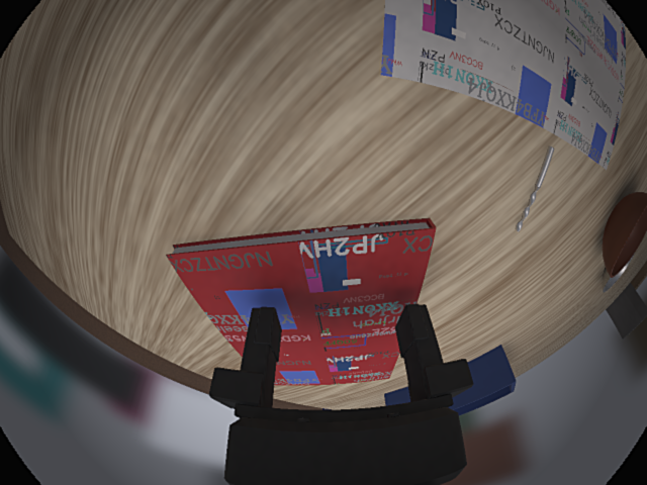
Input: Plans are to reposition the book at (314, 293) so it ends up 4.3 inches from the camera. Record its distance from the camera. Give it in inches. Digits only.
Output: 5
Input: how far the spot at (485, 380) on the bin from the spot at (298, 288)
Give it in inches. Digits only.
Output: 11.6
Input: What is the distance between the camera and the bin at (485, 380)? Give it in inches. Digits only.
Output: 8.5
